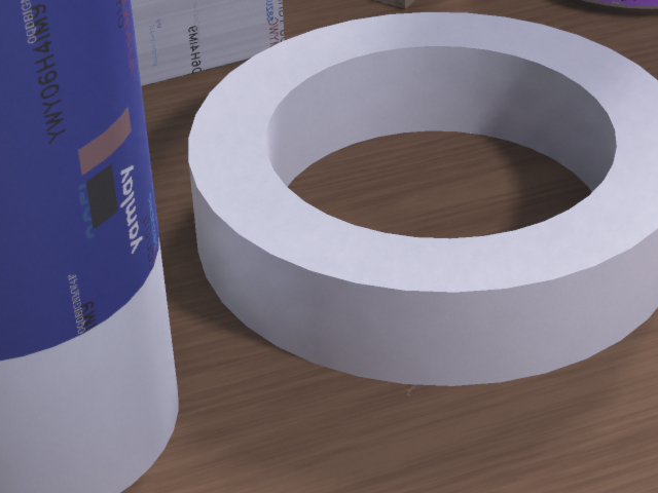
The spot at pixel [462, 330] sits 285 millimeters from the camera.
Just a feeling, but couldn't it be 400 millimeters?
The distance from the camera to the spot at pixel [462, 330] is 285 millimeters.
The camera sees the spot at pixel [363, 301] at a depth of 285 millimeters.
